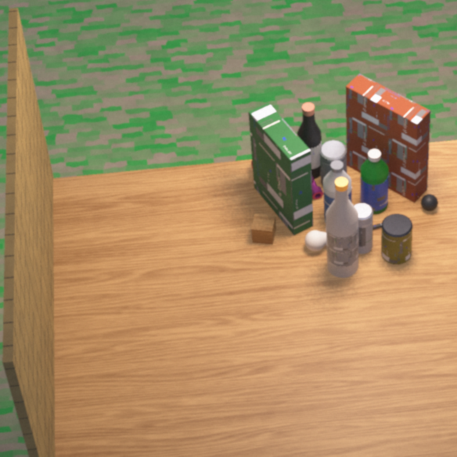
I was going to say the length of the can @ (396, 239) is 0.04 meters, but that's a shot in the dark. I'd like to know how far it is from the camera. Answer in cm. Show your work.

True size ≈ 12.4 cm
Edge pixels: (396, 214), (396, 264)
Apparent size = 264 - 214 = 50 px
Focal length ≈ 1670 px
Depth = focal length × true size / apparent size = 1670 × 12.4 / 50 = 414.2 cm
